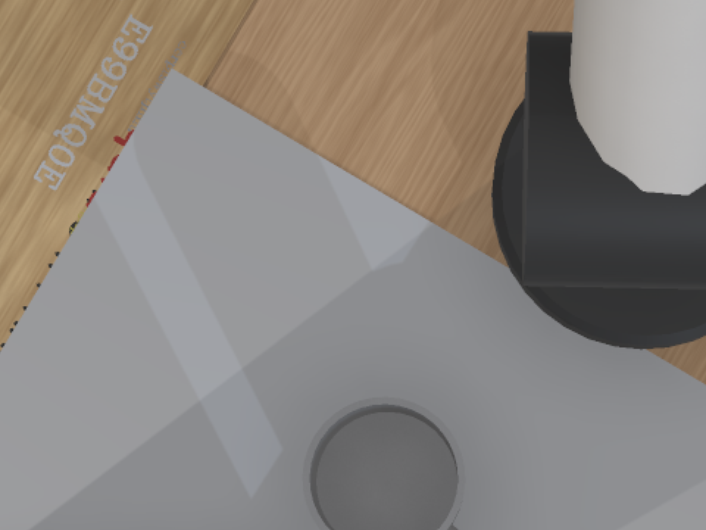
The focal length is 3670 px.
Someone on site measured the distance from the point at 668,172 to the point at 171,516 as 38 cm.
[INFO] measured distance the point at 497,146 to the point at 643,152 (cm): 27
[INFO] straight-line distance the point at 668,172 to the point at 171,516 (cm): 38
